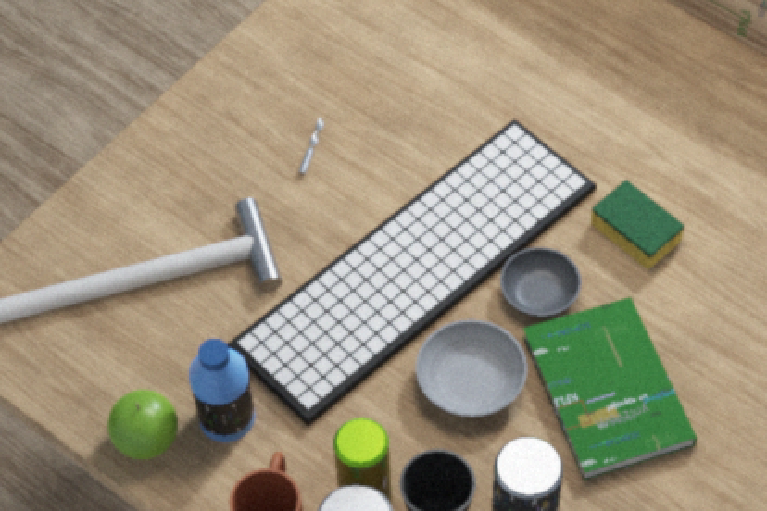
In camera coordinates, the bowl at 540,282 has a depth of 1.97 m.
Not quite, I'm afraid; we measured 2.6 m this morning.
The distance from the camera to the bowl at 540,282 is 2.6 m.
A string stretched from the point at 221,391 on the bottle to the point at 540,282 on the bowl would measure 0.51 m.
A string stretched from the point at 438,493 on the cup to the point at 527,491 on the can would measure 0.2 m.
